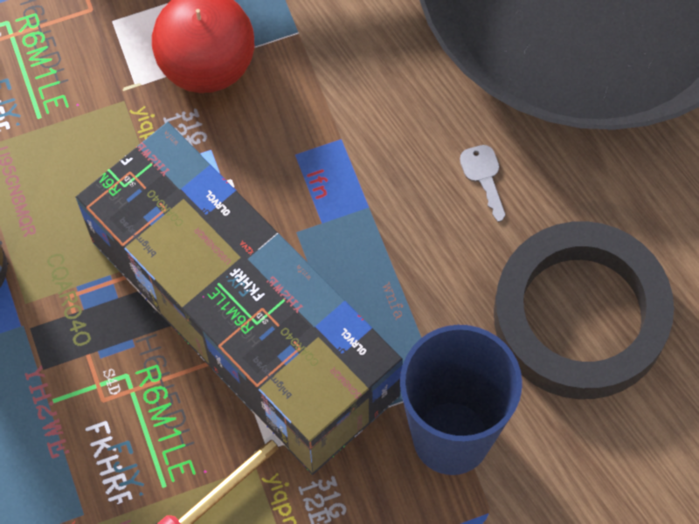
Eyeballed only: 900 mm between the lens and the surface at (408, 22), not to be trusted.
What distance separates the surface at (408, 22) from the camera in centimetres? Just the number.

121.7

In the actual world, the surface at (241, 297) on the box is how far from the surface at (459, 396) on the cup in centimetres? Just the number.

14.9

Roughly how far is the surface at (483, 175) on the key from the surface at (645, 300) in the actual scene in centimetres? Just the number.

13.5

